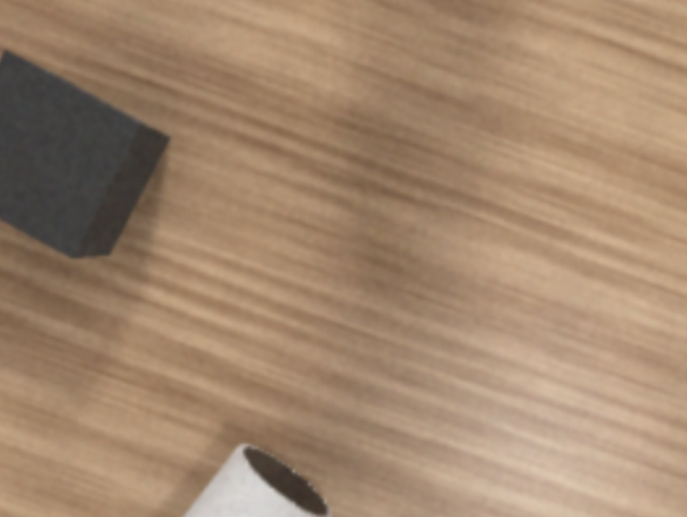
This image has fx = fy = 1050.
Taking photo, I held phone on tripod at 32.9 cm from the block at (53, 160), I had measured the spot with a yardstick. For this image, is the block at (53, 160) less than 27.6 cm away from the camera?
no

